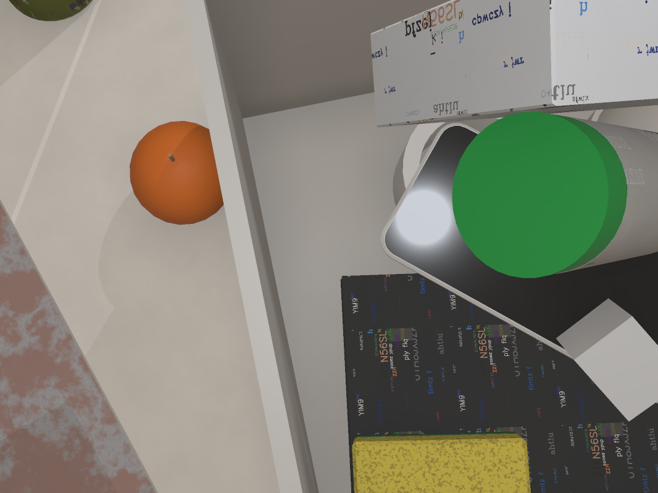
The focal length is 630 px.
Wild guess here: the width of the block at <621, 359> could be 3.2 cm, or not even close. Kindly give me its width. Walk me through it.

Depth ~ 27.1 cm
Endpoints: (594, 382), (648, 335)
Size in the image = sqrt((648 - 594)**2 + (382 - 335)**2) = 72 px
Physical size = depth * size in the image / focal length = 27.1 * 72 / 630 = 3.1 cm
